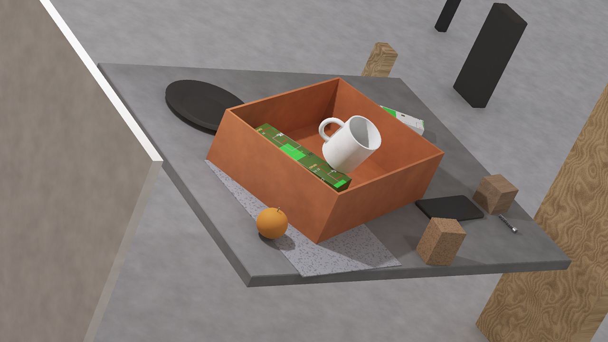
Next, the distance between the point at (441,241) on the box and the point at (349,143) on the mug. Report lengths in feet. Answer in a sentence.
It's about 0.9 ft.
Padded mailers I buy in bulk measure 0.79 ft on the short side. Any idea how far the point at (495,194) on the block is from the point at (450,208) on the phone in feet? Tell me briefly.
Roughly 0.4 ft in a straight line.
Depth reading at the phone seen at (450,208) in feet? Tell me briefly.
Estimated at 10.5 ft.
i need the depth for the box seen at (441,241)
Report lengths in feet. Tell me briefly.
Looks like 9.7 ft.
